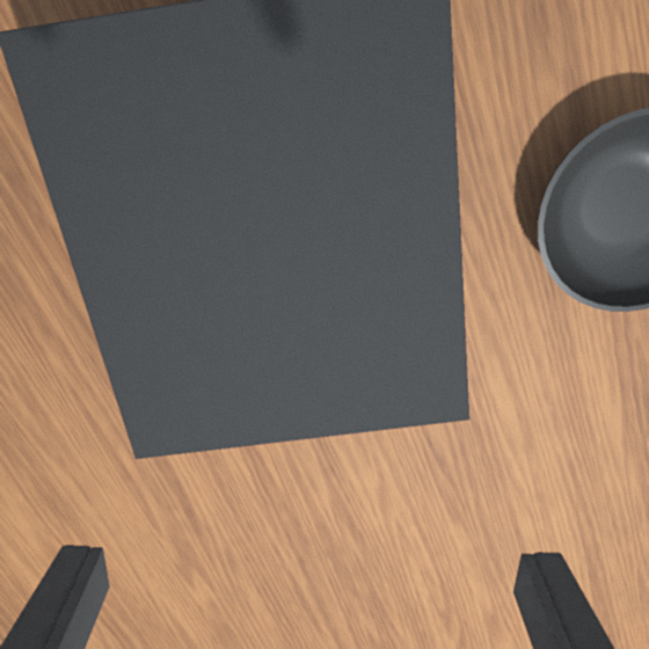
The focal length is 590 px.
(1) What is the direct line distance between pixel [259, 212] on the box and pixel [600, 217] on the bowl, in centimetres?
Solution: ~20.1 centimetres
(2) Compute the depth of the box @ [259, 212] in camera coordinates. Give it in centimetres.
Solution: ~27.8 centimetres
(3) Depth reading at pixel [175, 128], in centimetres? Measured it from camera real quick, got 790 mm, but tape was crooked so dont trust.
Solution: ~26.3 centimetres
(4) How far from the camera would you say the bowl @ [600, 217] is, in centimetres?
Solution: ~34.3 centimetres
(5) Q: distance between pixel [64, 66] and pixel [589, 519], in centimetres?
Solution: ~44 centimetres
